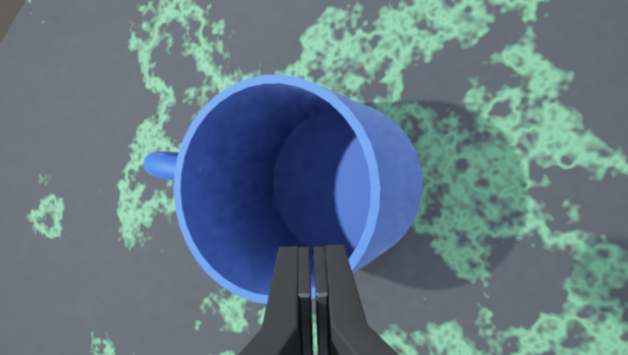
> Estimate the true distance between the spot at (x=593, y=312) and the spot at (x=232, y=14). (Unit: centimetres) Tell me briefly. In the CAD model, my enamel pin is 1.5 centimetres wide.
Roughly 22.3 cm.
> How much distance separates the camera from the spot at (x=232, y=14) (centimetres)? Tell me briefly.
Roughly 25.8 cm.
